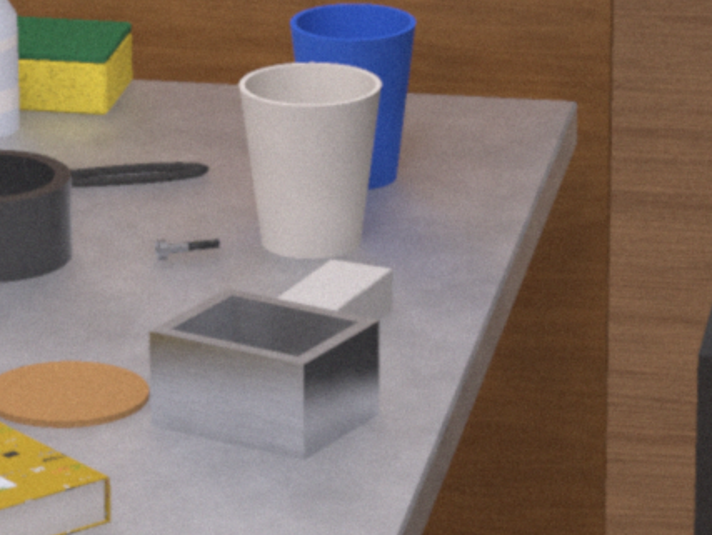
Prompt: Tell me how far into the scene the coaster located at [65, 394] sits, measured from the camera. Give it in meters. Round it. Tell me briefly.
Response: Looks like 2.6 m.

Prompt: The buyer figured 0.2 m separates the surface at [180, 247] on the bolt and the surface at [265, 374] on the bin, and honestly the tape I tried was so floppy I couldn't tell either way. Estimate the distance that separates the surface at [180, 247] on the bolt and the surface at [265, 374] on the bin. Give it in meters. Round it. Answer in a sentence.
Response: I get 0.3 m.

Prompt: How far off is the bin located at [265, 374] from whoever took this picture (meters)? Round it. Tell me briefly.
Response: About 2.6 m from the camera.

